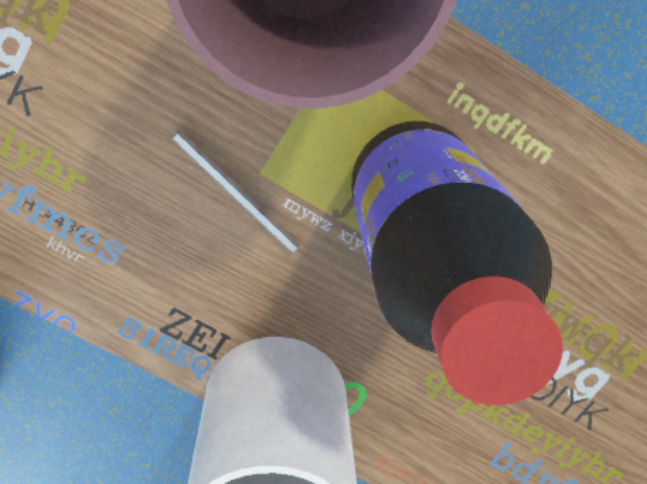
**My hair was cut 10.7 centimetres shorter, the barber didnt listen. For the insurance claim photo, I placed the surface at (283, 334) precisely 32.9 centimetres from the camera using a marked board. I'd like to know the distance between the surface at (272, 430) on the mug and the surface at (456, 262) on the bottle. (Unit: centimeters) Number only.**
11.4

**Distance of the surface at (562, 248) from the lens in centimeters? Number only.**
31.7

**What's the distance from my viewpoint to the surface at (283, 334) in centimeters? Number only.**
32.9

